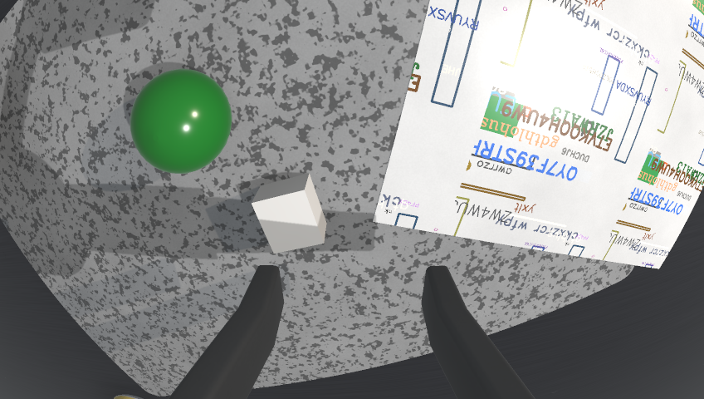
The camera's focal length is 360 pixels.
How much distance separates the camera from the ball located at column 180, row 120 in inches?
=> 4.1 inches
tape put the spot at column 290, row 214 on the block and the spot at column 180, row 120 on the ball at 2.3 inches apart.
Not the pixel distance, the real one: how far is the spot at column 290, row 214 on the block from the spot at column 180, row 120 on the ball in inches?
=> 2.3 inches
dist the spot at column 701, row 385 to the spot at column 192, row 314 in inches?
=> 26.4 inches
